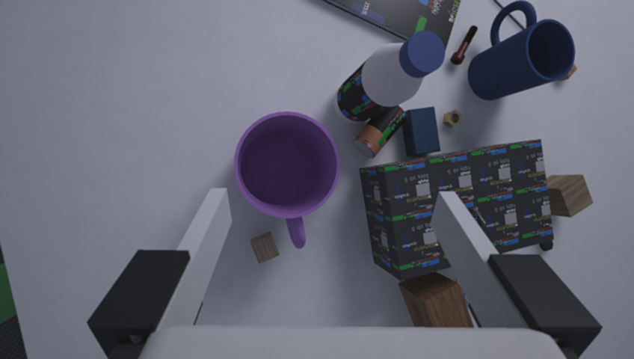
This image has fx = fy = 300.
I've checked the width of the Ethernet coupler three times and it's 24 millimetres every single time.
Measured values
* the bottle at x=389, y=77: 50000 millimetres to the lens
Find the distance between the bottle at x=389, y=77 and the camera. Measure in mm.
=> I think there's been a mix-up: it looks like 241 millimetres, not 50000 millimetres.
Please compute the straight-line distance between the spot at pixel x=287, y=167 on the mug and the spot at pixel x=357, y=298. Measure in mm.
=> roughly 181 millimetres
